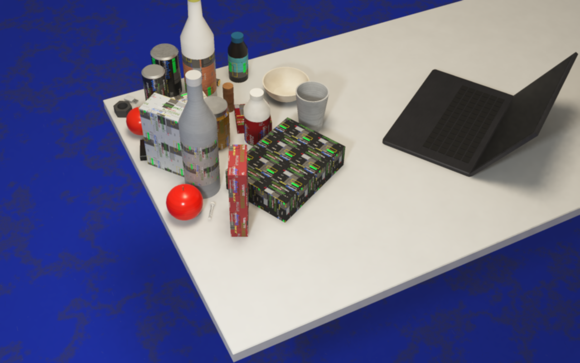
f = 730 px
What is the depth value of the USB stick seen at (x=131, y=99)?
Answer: 1.78 m
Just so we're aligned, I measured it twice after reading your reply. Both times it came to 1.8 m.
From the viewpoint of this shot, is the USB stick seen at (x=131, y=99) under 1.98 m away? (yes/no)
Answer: yes
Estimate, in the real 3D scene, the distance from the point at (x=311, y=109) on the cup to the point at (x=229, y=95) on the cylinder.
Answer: 0.21 m
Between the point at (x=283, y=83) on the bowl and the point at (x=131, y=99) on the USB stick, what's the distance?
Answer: 0.38 m
